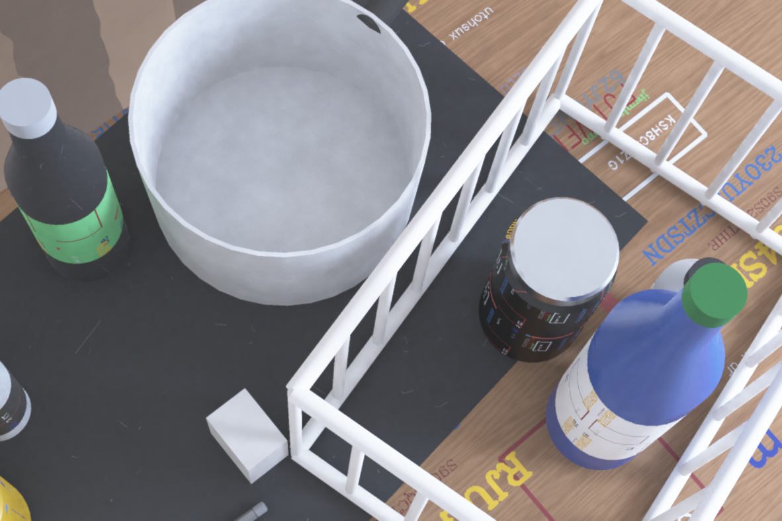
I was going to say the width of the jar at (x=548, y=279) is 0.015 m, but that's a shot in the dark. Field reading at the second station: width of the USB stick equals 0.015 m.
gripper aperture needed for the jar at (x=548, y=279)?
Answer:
approx. 0.072 m
